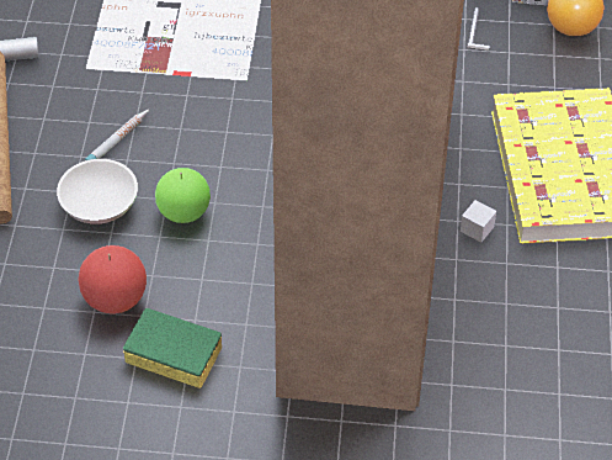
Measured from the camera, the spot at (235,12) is 6.9 ft away.
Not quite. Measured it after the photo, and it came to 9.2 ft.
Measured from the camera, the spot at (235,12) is 9.2 ft away.
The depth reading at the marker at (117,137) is 8.5 ft.
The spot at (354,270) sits 6.7 ft from the camera.
